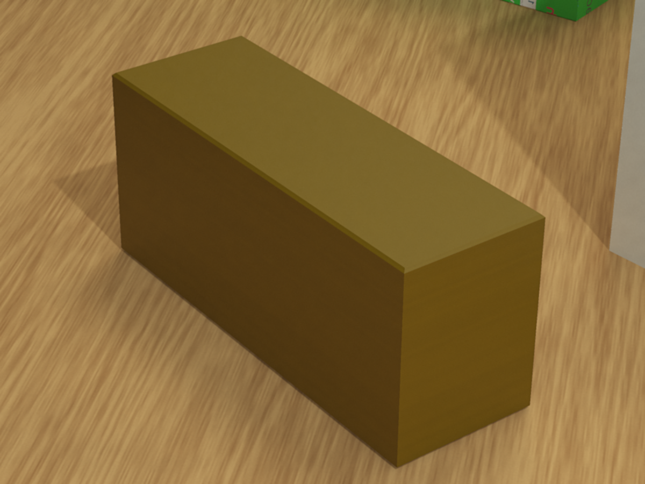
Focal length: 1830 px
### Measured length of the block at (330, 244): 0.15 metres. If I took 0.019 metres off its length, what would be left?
0.131 metres

